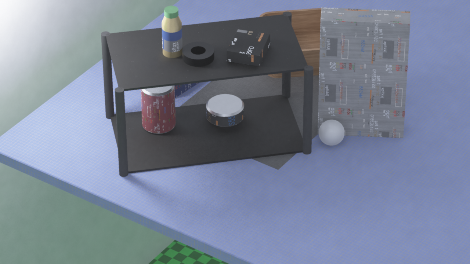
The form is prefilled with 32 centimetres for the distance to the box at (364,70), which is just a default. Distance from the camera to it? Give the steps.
True size ≈ 18.8 cm
Opposite edges: (319, 70), (407, 74)
Apparent size = √((407 - 319)² + (74 - 70)²) = 88 px
Focal length ≈ 1860 px
Distance = focal length × true size / apparent size = 1860 × 18.8 / 88 = 397.4 cm
